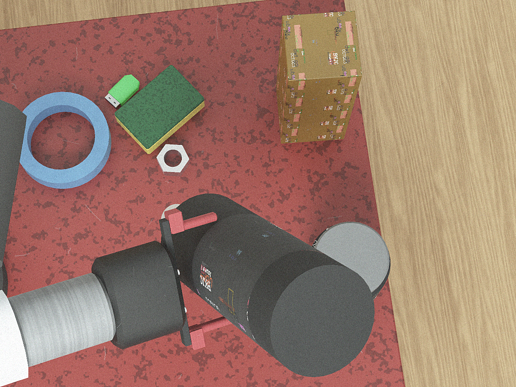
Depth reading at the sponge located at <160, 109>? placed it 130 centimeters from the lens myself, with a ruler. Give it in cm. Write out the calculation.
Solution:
Depth ≈ 130.0 cm (your figure)
Answer: 130.0 cm
